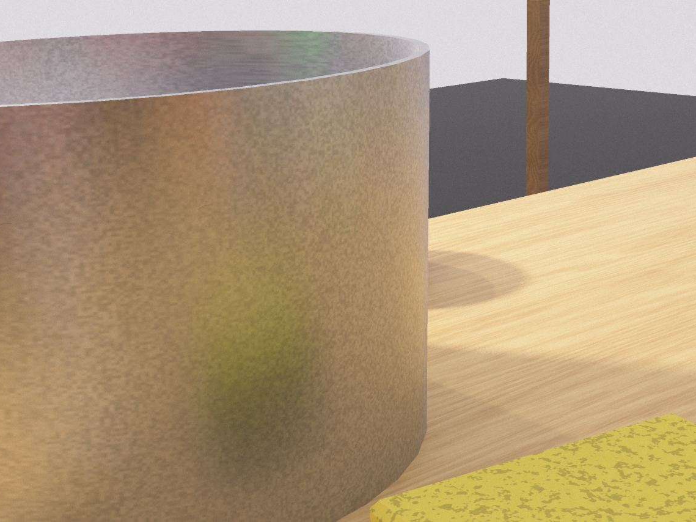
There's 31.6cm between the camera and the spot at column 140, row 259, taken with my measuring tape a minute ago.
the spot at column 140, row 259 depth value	31.6cm.
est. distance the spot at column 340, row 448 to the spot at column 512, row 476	7.8cm.
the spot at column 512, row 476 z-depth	30.6cm.
